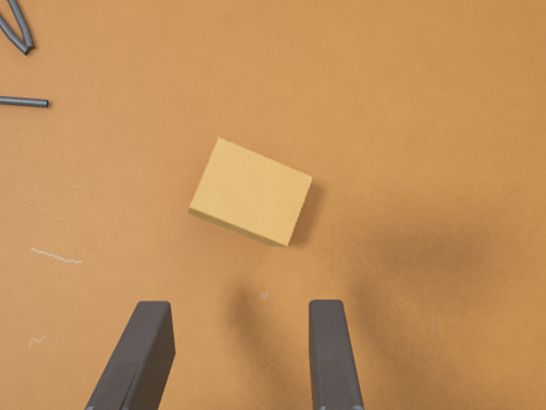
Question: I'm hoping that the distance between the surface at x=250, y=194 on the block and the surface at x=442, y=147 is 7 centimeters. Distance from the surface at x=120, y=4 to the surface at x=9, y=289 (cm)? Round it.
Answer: 13

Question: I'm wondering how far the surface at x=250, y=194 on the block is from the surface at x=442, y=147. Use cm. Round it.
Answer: 11

